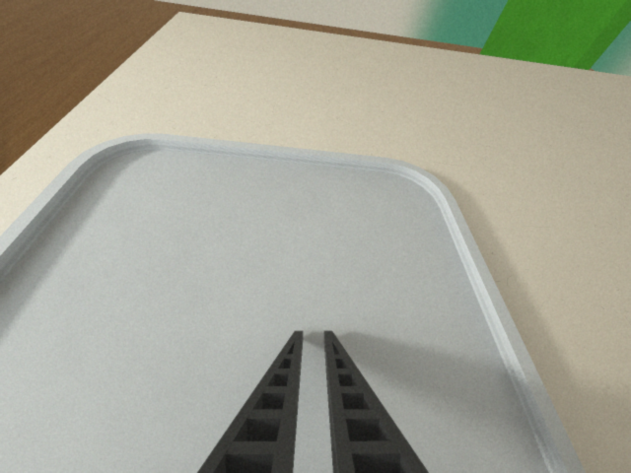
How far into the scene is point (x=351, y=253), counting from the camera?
16.7 cm

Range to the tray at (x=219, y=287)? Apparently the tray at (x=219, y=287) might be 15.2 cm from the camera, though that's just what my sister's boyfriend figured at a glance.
14.2 cm

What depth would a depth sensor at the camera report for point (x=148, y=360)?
11.7 cm

